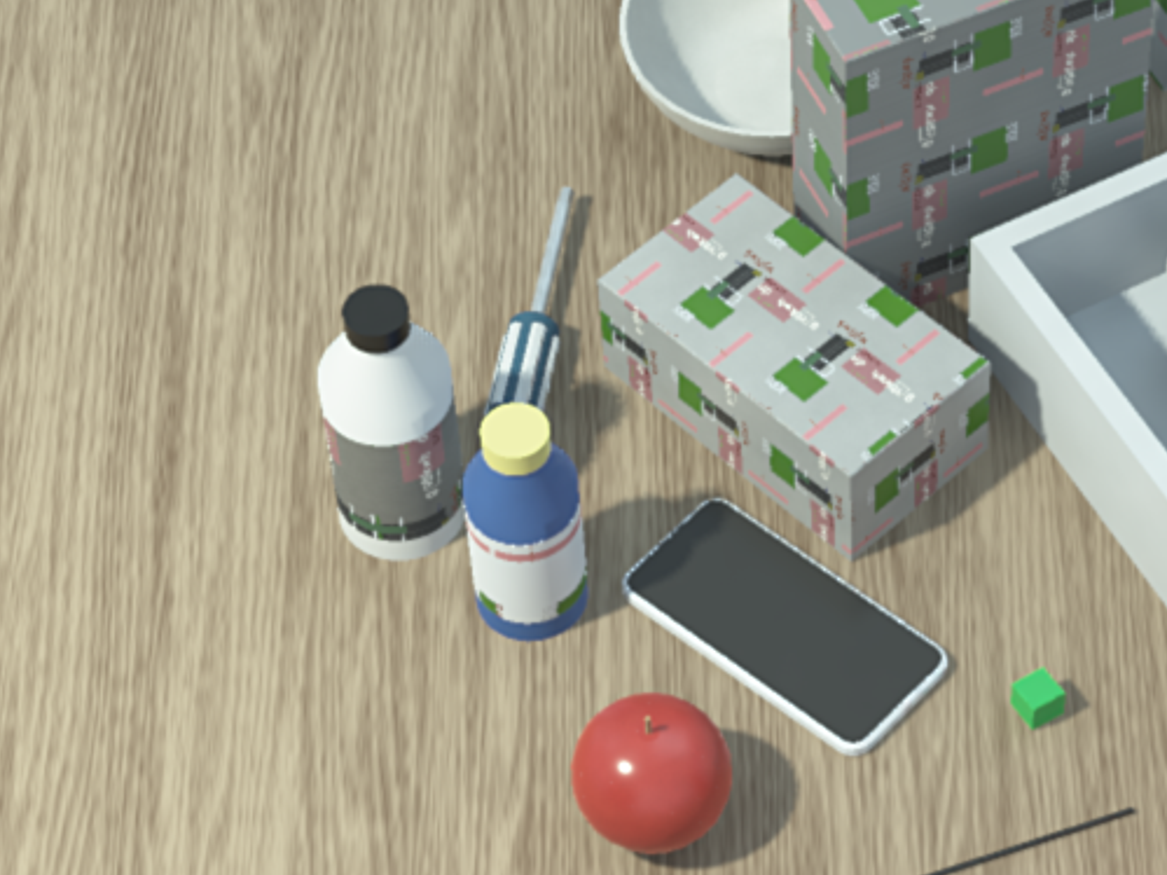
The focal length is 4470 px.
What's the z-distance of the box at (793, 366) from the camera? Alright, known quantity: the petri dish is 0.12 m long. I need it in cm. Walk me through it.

Real size ≈ 17.9 cm
Endpoints: (645, 244), (944, 481)
Size in pixels = √((944 − 645)² + (481 − 244)²) = 382 px
Depth = focal length × real size ÷ size in pixels = 4470 × 17.9 ÷ 382 = 209.5 cm
